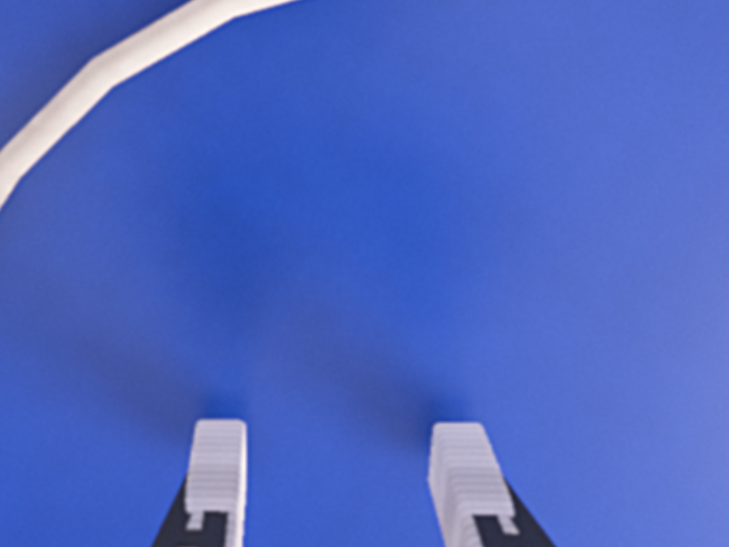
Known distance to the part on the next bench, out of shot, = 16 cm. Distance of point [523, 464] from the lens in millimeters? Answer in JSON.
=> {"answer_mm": 130}
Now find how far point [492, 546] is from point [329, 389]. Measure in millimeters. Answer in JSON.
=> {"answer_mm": 34}
